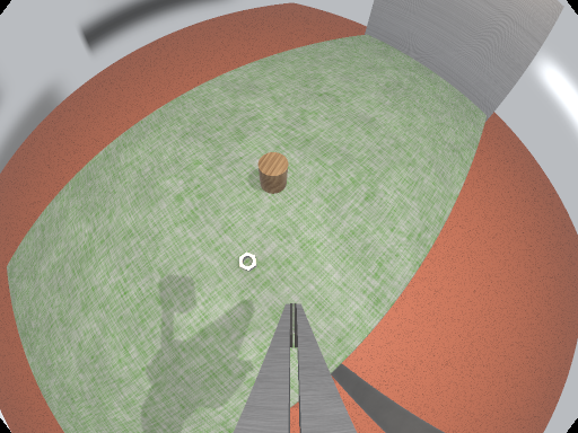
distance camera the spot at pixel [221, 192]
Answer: I'd say 11.6 inches.
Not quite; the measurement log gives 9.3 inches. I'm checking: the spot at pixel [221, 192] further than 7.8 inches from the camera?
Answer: yes
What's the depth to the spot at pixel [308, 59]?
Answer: It's 14.7 inches away.
